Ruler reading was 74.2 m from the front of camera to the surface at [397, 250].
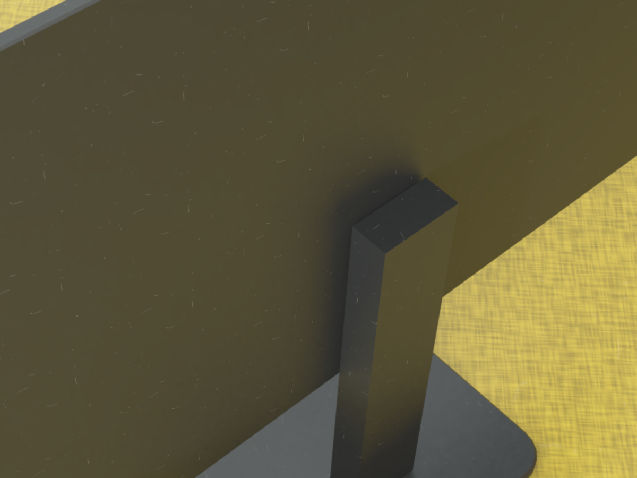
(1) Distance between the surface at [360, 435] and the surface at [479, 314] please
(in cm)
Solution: 23 centimeters.
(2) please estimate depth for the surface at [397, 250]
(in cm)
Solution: It looks closer to 74.2 centimeters, so I'd double-check that 74.2 m.
